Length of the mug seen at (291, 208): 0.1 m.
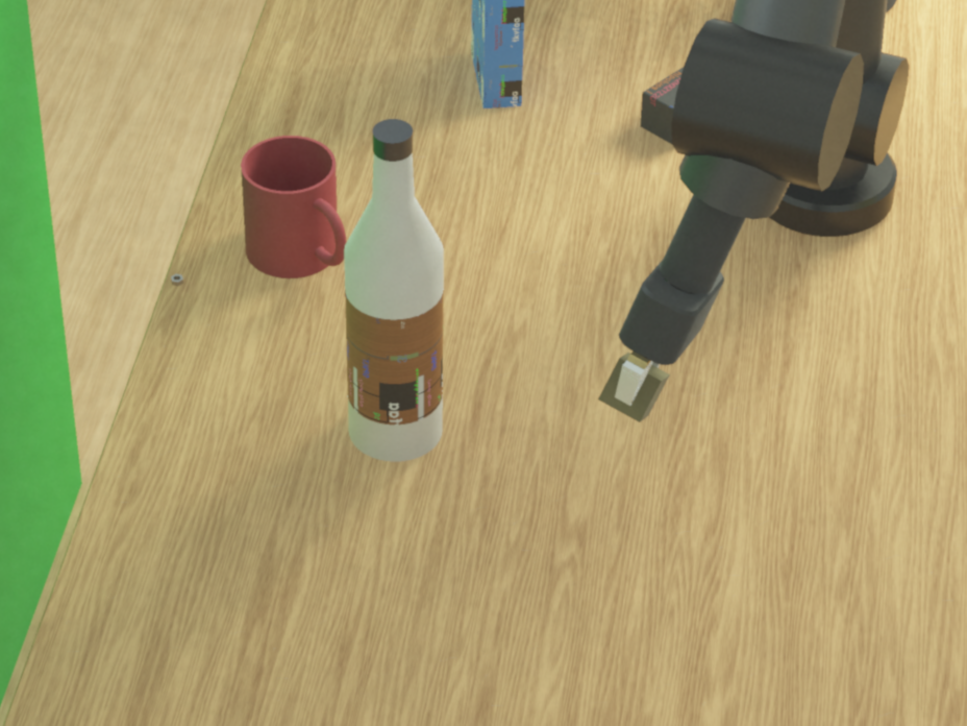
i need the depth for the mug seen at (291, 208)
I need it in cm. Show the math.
Real span ≈ 10.0 cm (as stated)
Endpoints: (289, 135), (297, 278)
Apparent span = sqrt((297 - 289)^2 + (278 - 135)^2) = 143 px
Focal length ≈ 2690 px
Depth = focal length * real span / apparent span = 2690 * 10.0 / 143 = 188.1 cm
